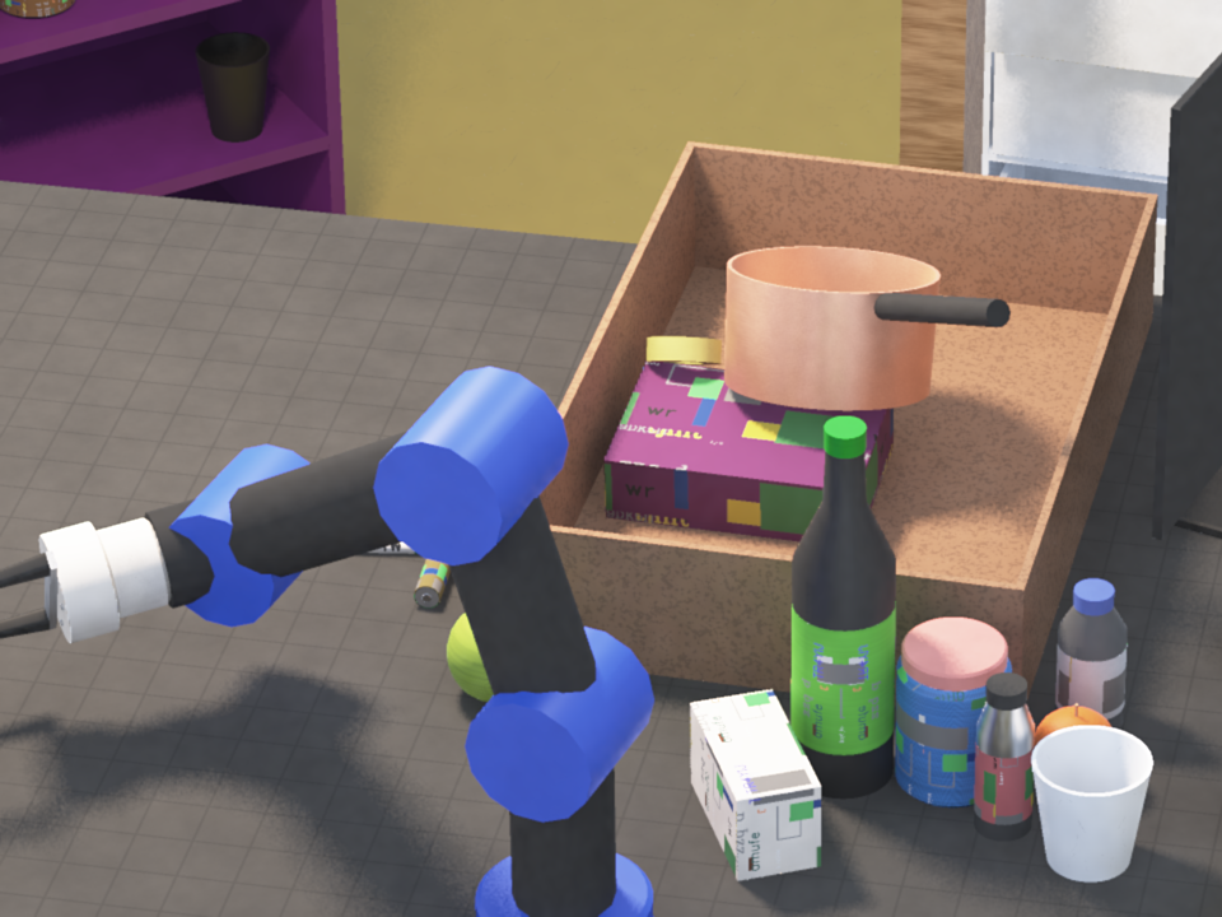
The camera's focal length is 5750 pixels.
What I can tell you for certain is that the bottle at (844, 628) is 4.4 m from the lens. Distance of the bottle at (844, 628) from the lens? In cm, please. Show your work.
Depth = 440.0 cm (given)
There's nothing to calculate: the depth is 440.0 cm.
